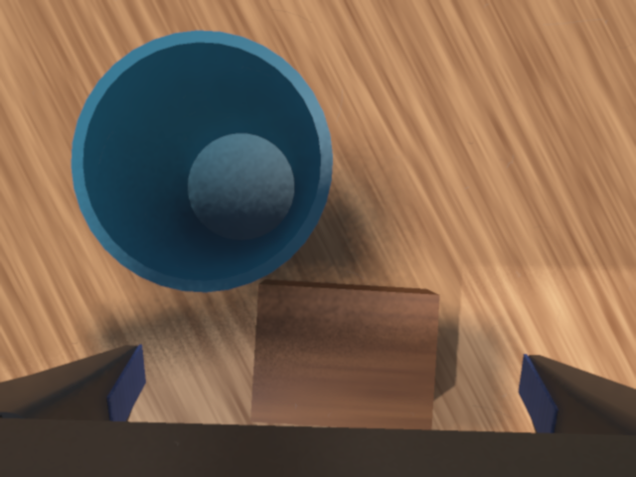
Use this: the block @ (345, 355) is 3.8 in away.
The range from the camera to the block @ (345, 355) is 3.8 in.
